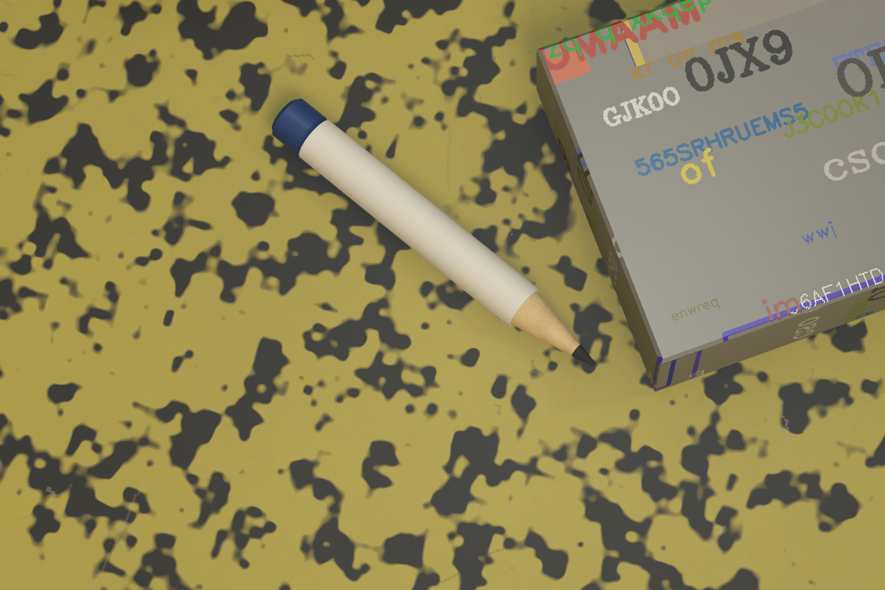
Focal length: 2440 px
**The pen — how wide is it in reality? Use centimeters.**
Approximately 1 cm

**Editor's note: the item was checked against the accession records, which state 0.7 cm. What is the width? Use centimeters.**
0.7 cm

